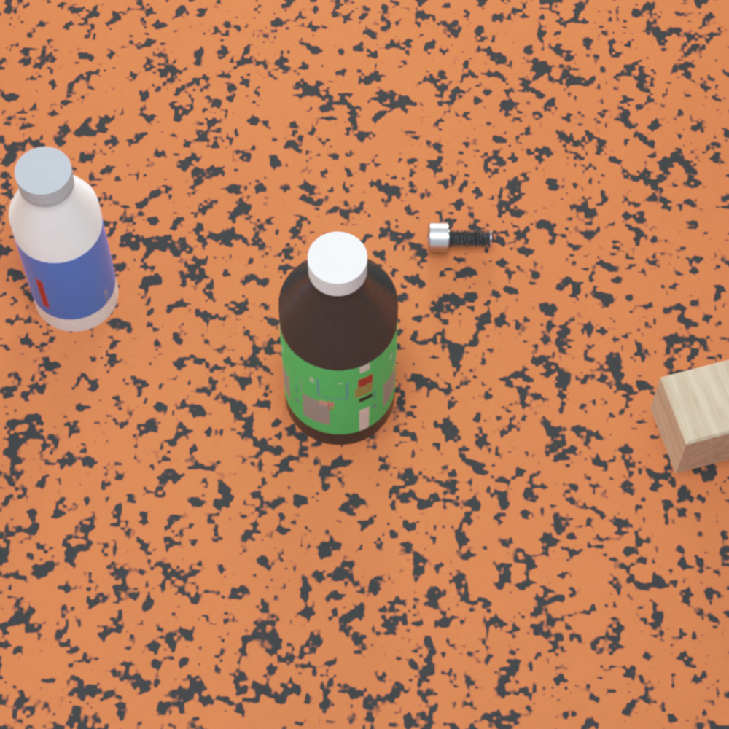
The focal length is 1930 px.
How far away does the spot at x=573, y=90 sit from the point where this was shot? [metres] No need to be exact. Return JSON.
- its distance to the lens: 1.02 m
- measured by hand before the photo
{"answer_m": 1.02}
